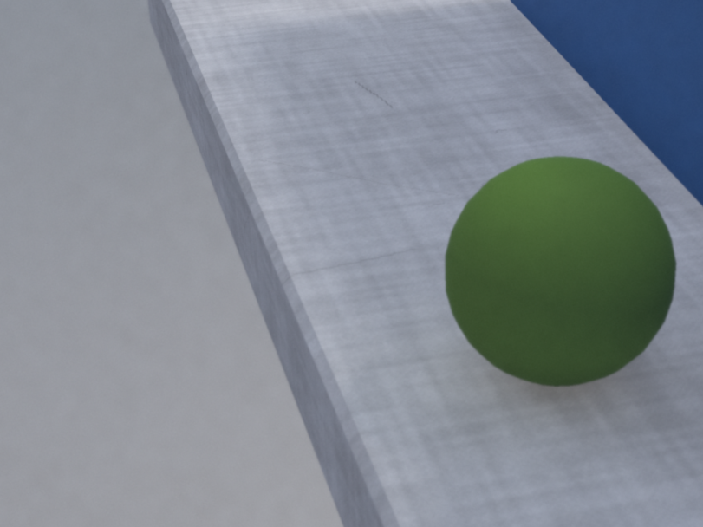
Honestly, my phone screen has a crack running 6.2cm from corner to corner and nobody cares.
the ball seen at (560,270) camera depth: 26cm
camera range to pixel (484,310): 27cm
